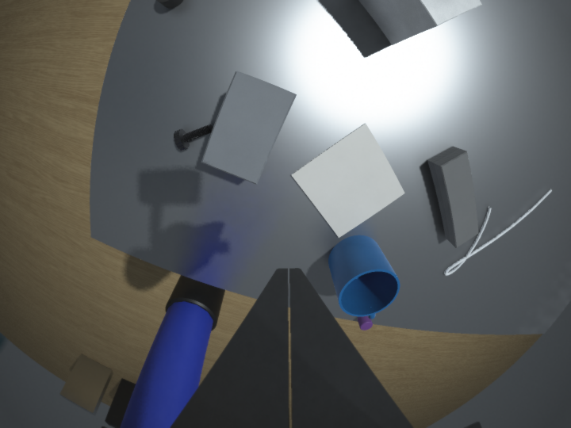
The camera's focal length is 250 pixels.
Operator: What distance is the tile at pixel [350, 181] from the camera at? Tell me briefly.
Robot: The depth is 0.284 metres.
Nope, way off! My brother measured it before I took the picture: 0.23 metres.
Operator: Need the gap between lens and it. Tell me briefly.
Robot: 0.23 metres.
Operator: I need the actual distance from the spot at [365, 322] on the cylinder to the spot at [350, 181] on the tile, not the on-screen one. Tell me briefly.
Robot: Straight line: 0.194 metres.
